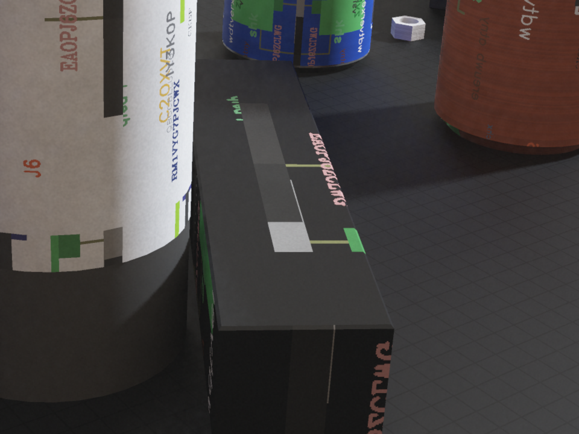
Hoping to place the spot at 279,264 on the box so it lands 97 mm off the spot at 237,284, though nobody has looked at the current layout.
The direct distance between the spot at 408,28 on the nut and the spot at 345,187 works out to 194 mm.
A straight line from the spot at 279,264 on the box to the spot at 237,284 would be 16 mm long.
